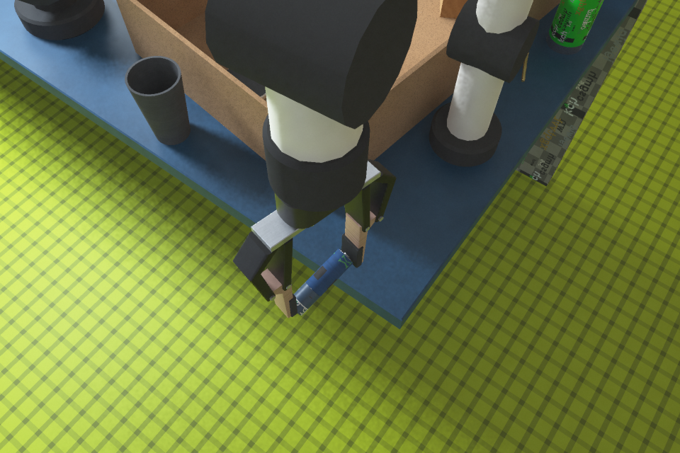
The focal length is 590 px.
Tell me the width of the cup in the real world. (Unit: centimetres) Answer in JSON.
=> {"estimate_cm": 6}
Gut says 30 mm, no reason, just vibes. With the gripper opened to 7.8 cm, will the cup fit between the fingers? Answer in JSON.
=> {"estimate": true}
